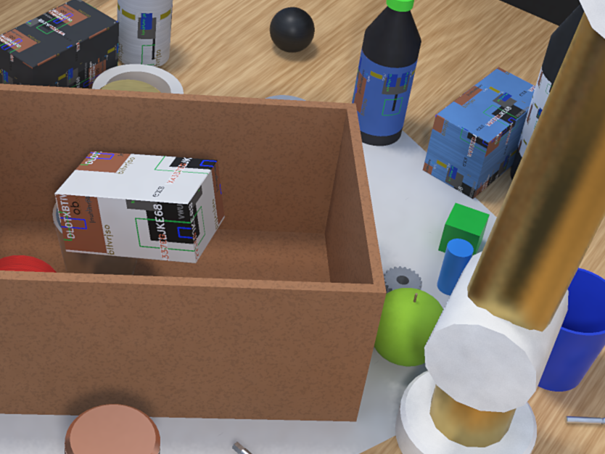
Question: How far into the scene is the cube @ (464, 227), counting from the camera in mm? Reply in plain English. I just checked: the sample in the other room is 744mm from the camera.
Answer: I'd say 1332 millimeters.

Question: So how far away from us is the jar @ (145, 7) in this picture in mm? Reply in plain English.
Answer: About 1469 millimeters.

